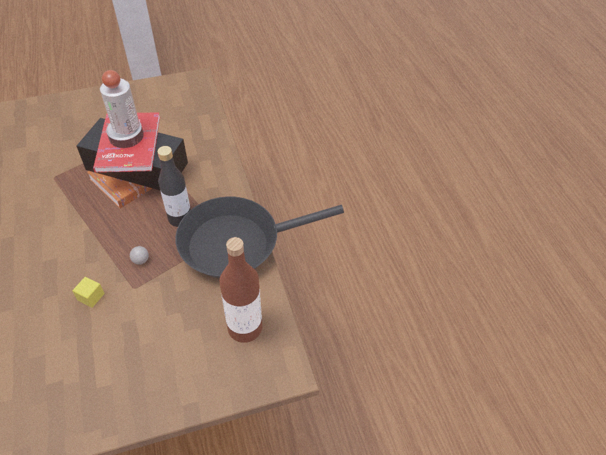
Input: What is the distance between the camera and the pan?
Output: About 1432 mm.
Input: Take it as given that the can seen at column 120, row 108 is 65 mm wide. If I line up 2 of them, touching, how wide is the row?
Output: 130 mm.
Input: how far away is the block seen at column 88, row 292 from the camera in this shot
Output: About 1258 mm.
